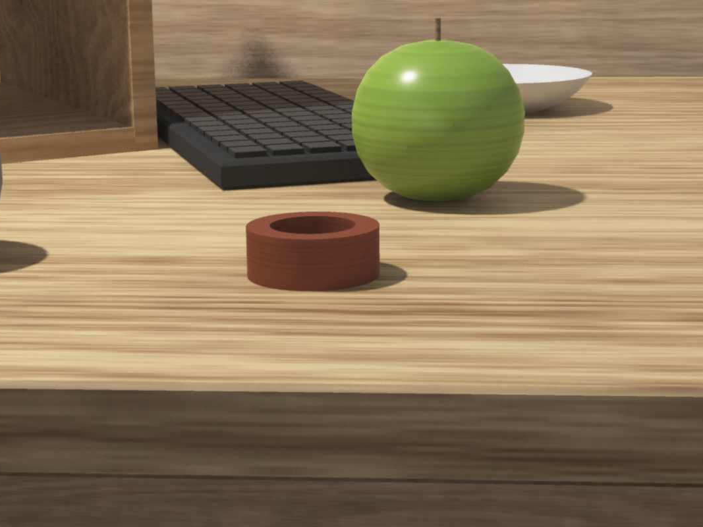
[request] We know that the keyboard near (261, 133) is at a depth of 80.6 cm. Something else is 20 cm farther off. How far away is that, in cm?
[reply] 100.6
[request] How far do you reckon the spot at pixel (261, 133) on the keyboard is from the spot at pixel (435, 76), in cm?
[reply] 16.5
